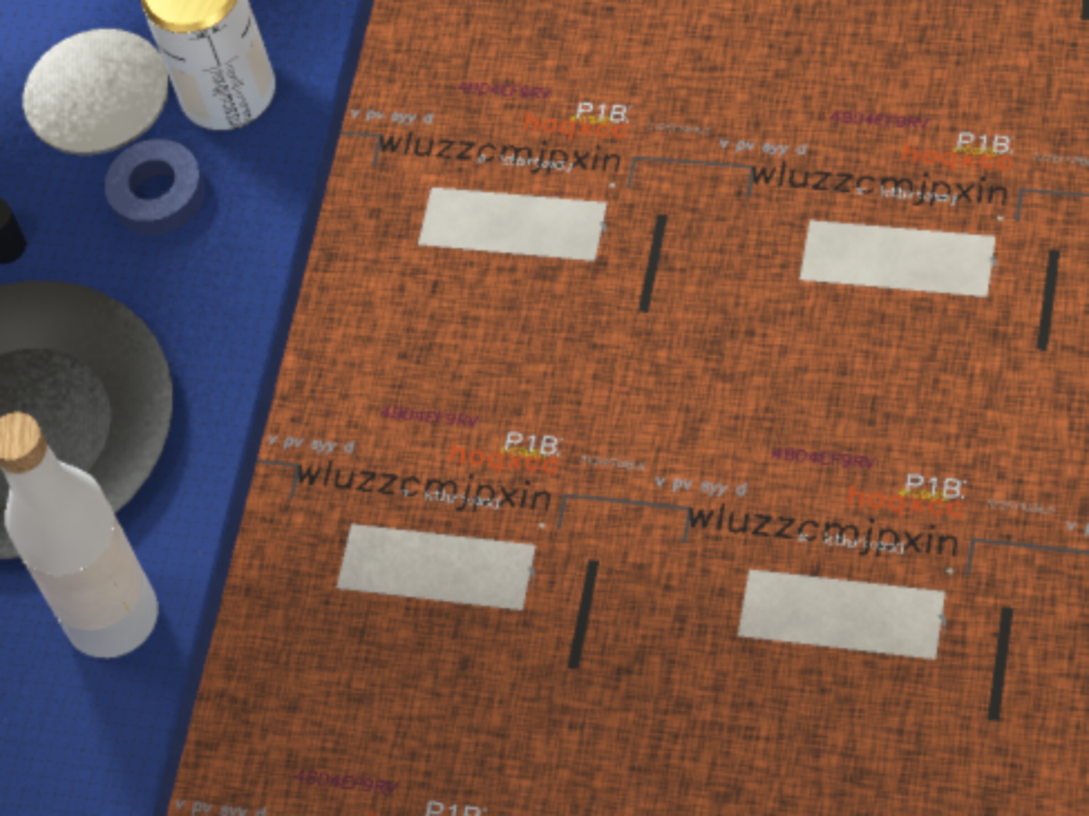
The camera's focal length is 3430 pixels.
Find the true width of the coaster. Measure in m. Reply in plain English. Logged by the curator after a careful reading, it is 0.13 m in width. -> It's 0.13 m.
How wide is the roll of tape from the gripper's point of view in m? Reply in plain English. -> 0.08 m
